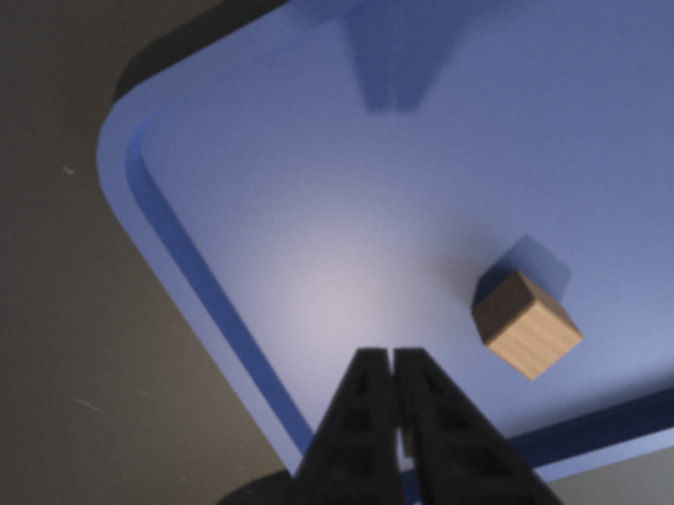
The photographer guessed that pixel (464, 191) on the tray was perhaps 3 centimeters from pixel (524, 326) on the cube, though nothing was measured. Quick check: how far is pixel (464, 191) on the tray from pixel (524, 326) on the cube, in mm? 41
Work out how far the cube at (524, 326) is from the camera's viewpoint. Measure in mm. 147
